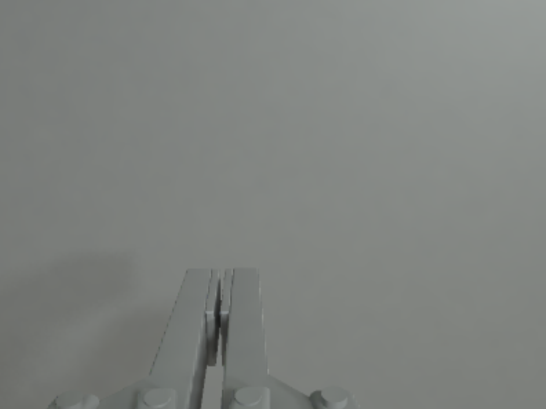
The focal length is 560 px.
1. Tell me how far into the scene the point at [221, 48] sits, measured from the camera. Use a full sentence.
The depth of the point at [221, 48] is 18.4 centimetres.
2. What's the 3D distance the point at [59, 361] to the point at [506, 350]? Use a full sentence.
The 3D distance between the point at [59, 361] and the point at [506, 350] comes to 18.2 centimetres.
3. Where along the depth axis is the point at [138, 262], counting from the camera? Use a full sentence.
The camera depth at the point at [138, 262] is 21.3 centimetres.
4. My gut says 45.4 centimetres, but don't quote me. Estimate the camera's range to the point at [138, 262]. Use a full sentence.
The depth of the point at [138, 262] is 21.3 centimetres.
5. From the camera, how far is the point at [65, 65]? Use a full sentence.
The range from the camera to the point at [65, 65] is 18.7 centimetres.
